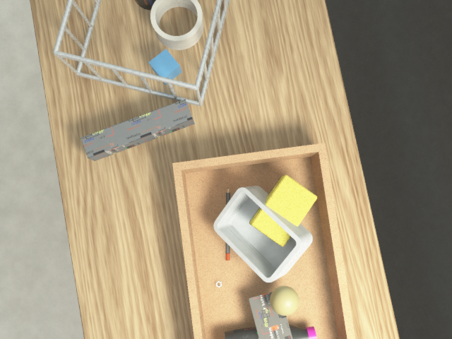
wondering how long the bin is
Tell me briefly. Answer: My estimate is 14.7 cm.
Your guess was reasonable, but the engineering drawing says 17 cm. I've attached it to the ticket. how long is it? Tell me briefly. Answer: From what you told me, 17 cm.
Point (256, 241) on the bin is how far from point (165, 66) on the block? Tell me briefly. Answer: It comes to 40.8 cm.
